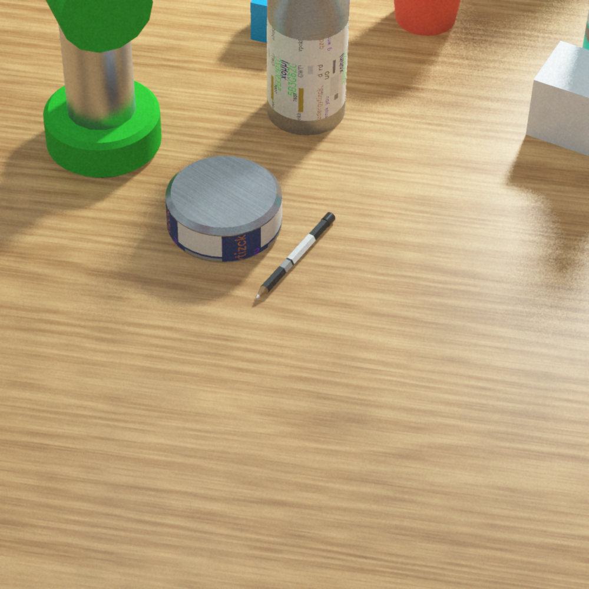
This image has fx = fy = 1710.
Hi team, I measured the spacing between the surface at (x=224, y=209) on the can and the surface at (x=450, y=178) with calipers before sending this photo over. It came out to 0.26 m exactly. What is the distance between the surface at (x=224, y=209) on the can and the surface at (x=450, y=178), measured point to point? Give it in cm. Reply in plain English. The stated value is 26 centimetres.
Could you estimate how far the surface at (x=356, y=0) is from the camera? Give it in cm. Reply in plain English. 200.7 centimetres.
